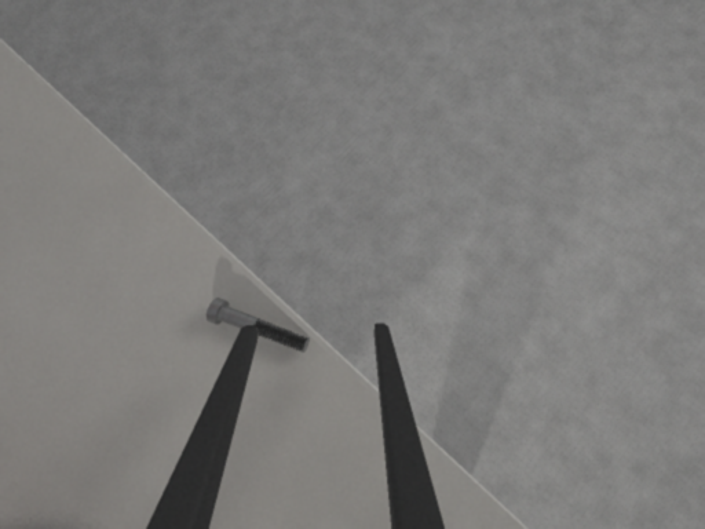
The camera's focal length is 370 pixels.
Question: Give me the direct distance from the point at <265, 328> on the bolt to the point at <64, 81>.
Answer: 1.56 meters

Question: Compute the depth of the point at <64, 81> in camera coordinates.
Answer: 1.22 meters

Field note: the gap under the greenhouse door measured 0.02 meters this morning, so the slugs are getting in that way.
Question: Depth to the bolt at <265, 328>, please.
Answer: 0.13 meters

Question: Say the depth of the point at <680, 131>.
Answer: 1.11 meters

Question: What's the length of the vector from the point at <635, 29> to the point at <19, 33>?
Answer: 2.07 meters

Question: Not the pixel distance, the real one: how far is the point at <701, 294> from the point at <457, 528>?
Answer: 1.25 meters

